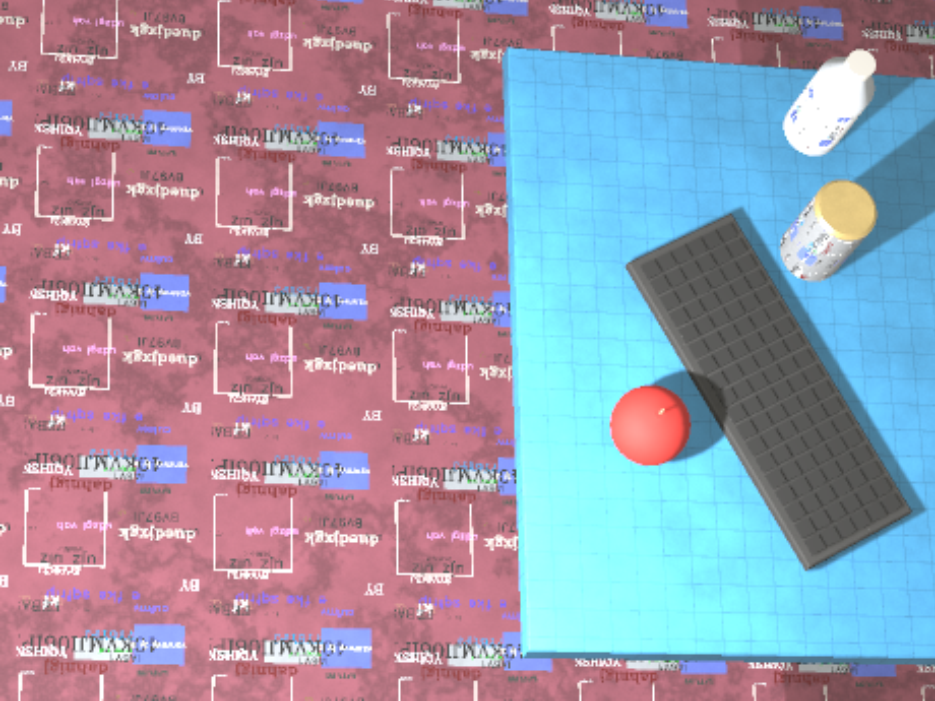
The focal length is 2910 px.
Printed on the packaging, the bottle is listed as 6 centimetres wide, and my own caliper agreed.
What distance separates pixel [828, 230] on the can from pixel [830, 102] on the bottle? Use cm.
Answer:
14
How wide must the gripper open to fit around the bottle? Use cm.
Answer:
6
